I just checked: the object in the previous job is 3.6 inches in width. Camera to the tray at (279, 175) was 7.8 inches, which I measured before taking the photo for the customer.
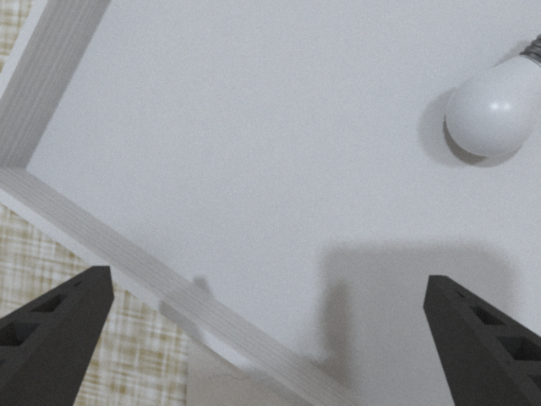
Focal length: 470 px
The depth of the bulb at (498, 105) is 6 inches.
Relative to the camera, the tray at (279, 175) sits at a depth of 7.8 inches.
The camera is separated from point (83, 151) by 8.4 inches.
